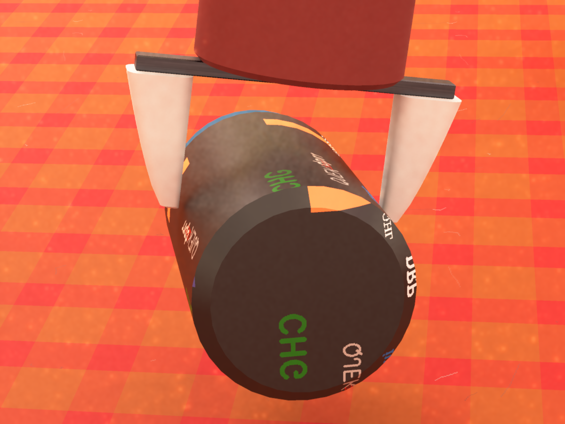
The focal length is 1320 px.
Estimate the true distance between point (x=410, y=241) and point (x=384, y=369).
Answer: Roughly 11.7 centimetres
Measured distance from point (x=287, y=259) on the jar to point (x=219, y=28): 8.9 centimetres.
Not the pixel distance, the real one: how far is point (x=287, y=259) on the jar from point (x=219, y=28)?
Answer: 8.9 centimetres
